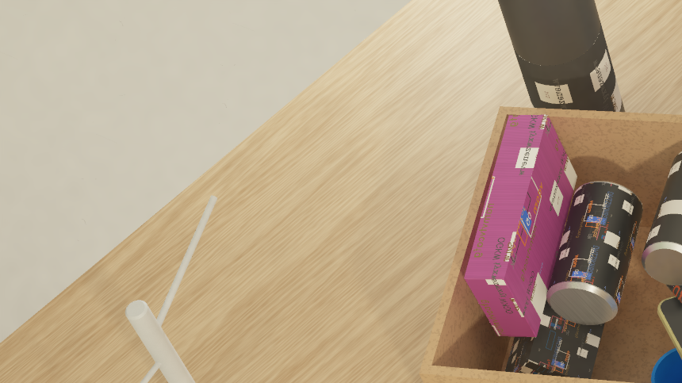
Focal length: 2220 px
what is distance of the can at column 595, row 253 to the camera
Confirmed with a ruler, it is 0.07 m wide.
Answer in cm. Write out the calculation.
True size = 7.0 cm (given)
Edge pixels: (560, 243), (629, 261)
Size in the image = √((629 - 560)² + (261 - 243)²) = 71 px
Distance = focal length × true size / size in the image = 2220 × 7.0 / 71 = 218.9 cm
